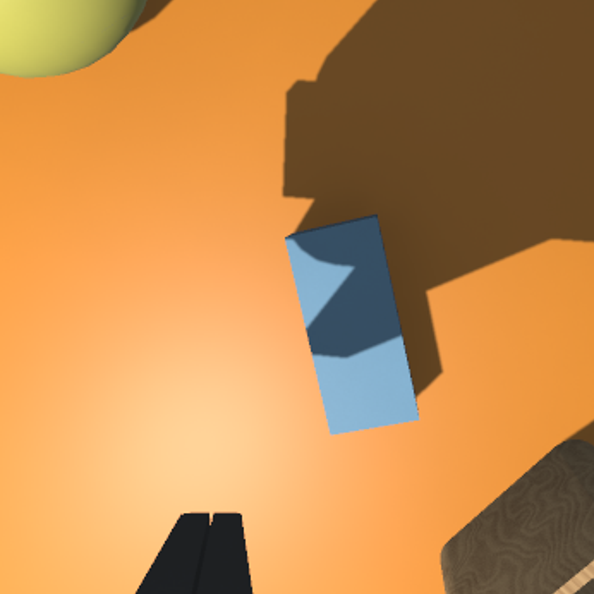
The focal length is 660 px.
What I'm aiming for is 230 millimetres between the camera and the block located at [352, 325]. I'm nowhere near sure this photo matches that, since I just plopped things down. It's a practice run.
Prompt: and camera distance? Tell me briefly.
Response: That's 183 millimetres.

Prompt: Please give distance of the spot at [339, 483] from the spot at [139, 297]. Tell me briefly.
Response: approx 87 millimetres

